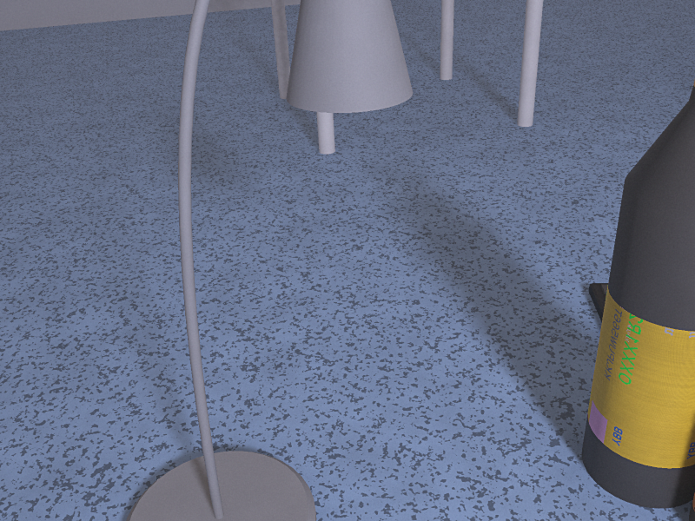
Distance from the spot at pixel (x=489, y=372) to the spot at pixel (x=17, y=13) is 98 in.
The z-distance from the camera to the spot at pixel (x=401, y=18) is 92.4 in.
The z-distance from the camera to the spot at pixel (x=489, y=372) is 25.5 in.
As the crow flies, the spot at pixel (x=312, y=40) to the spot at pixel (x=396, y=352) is 14.1 in.
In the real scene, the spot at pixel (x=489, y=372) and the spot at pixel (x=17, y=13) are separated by 98 in, point to point.
